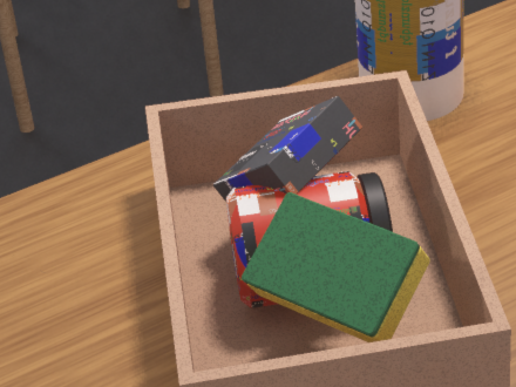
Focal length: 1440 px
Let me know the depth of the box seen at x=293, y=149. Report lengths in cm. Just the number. 97.2
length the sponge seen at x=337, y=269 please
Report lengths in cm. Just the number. 10.5
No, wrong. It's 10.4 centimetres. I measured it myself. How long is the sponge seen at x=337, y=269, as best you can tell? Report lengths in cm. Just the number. 10.4
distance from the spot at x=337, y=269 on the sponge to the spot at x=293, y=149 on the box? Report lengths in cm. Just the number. 10.9
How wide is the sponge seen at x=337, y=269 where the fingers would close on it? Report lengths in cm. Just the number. 6.8
